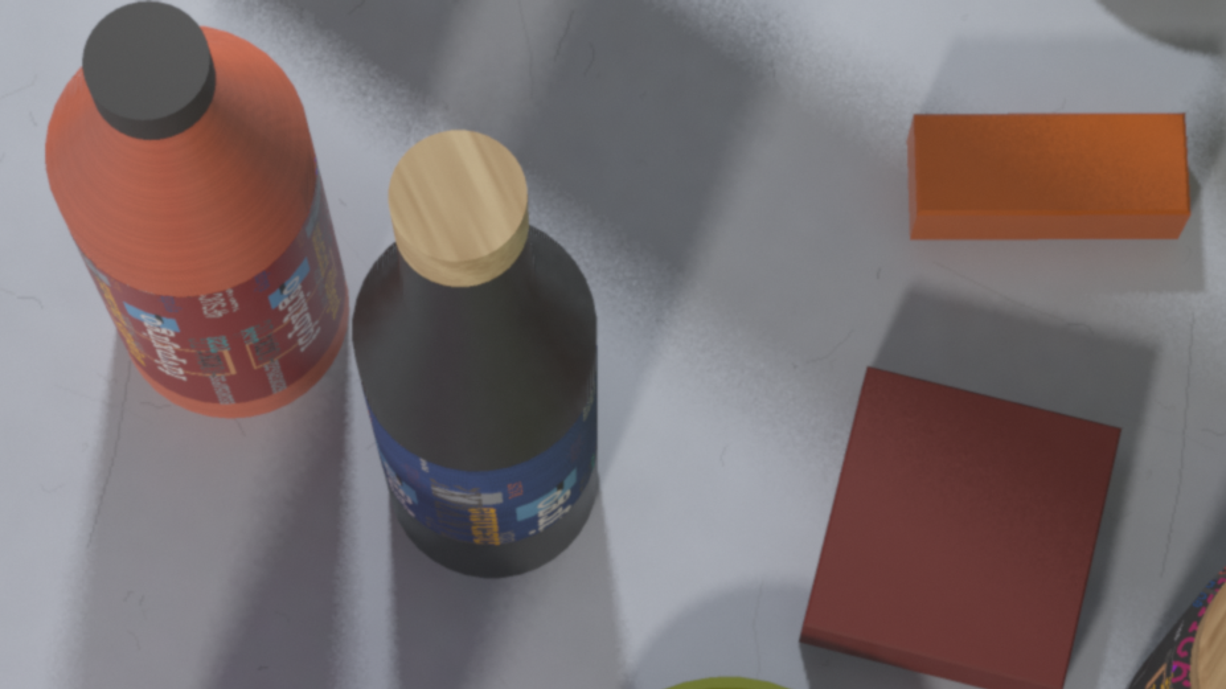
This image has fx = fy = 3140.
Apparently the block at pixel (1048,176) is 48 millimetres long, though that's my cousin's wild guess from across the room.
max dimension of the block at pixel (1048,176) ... 80 millimetres
